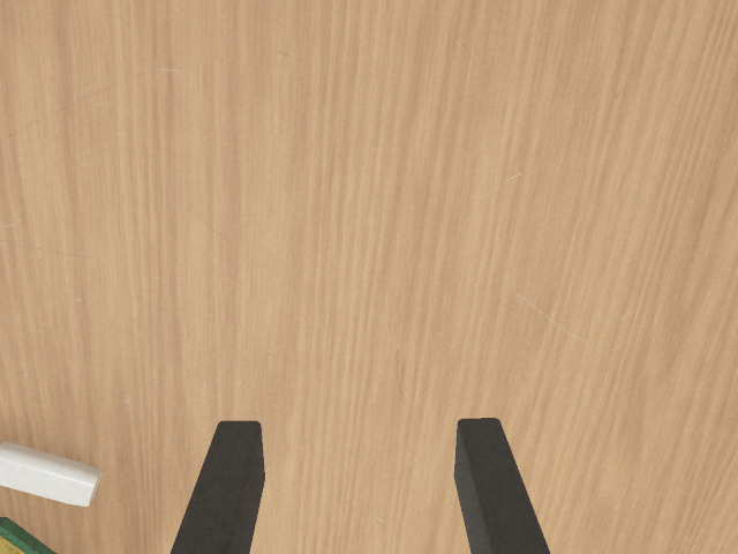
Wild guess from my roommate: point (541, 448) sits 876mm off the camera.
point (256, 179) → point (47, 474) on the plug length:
119mm
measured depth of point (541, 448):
205mm
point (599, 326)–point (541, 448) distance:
49mm
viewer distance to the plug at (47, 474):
190mm
